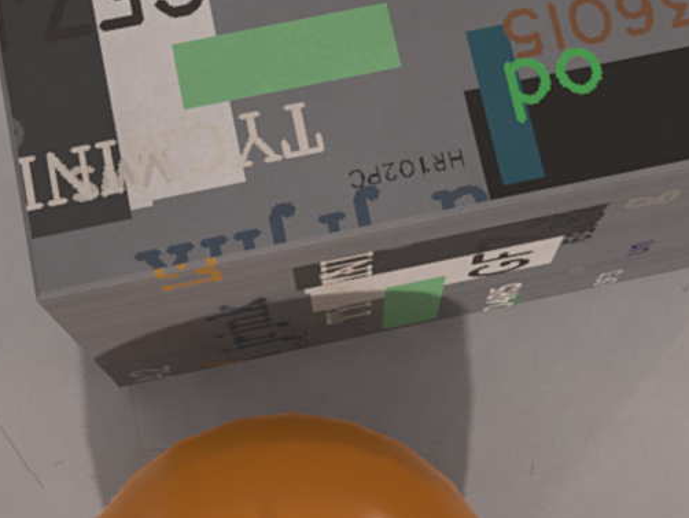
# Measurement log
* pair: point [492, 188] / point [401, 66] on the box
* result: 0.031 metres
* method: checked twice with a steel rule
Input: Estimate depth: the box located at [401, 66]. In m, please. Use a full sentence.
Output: In camera coordinates, the box located at [401, 66] has a depth of 0.28 metres.
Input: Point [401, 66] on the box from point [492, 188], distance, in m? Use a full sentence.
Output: A string stretched from point [401, 66] on the box to point [492, 188] would measure 0.031 metres.
